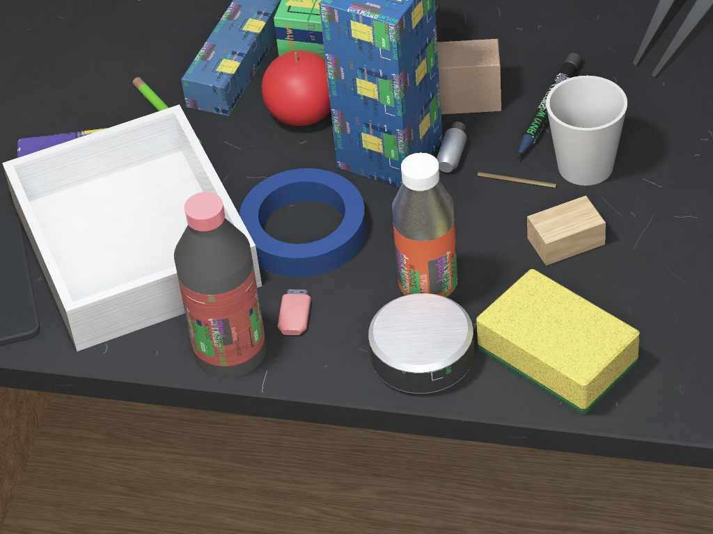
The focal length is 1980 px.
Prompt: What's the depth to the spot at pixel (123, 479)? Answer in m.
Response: 2.5 metres

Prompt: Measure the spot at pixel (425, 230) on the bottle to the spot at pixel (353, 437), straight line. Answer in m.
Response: 1 metre

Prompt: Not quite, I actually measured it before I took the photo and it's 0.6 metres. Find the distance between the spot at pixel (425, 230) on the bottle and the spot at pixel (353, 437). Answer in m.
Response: 0.6 metres

